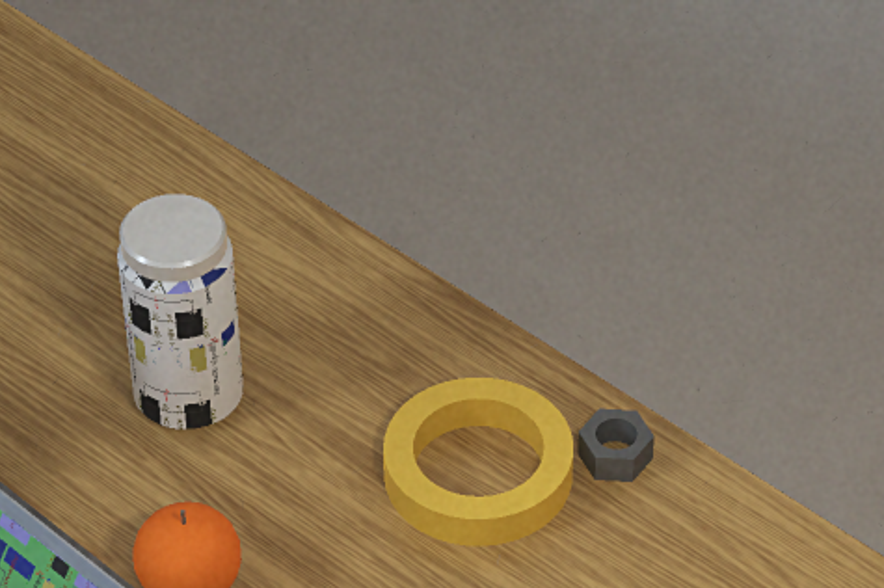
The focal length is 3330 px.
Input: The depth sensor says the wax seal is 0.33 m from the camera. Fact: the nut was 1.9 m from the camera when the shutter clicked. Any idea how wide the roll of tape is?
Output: 0.11 m
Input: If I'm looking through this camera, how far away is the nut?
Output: 1.9 m
